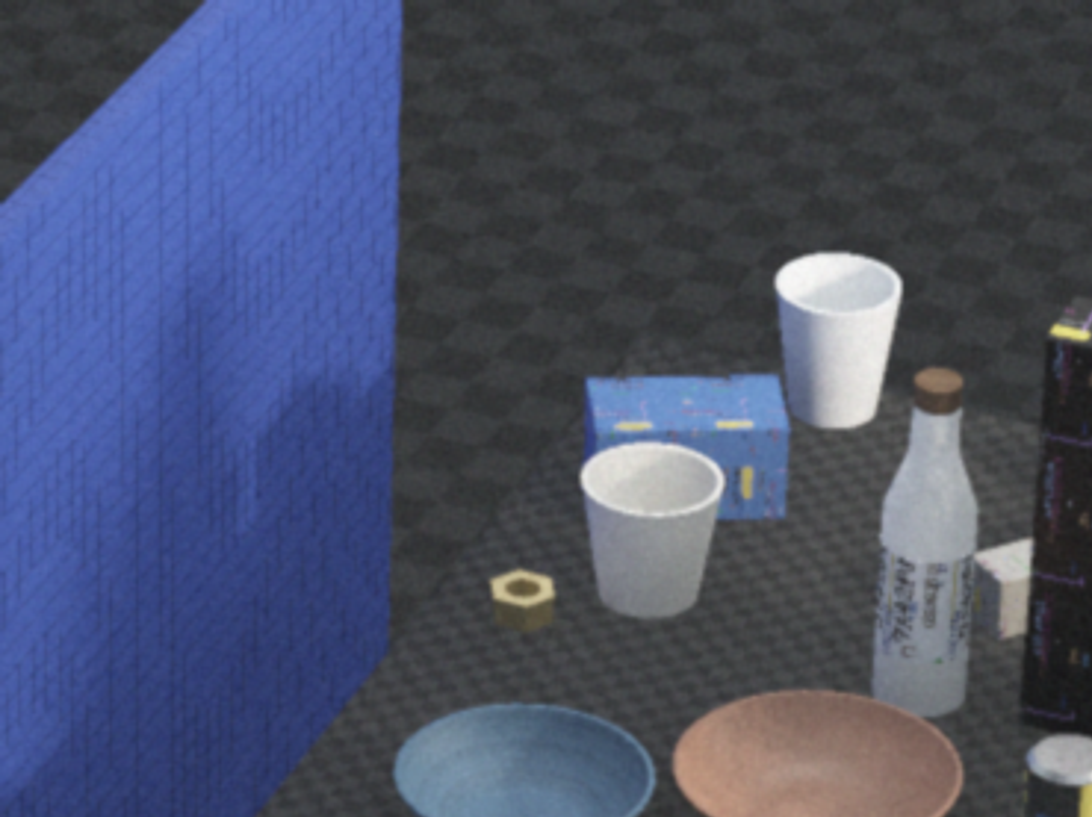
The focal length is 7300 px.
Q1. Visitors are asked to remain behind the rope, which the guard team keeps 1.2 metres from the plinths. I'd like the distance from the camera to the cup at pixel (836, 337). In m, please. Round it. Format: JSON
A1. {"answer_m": 4.9}

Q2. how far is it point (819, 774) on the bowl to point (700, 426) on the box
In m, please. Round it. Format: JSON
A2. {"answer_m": 0.3}

